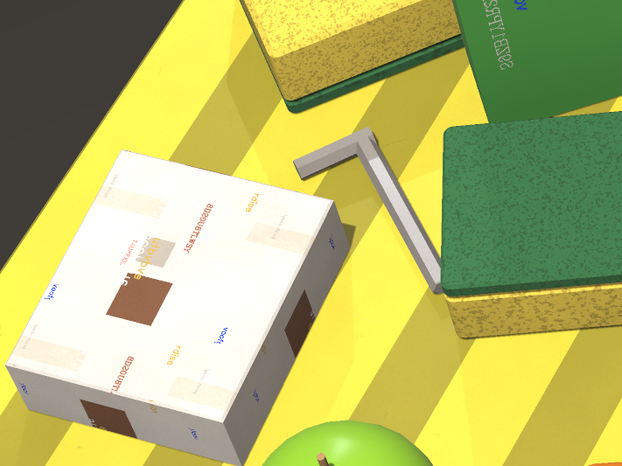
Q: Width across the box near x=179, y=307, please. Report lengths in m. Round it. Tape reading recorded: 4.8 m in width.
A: I think there's been a mix-up: it looks like 0.08 m, not 4.8 m.
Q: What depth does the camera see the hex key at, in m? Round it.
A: Around 1.11 m
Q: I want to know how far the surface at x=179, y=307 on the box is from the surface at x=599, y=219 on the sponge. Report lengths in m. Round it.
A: Around 0.13 m
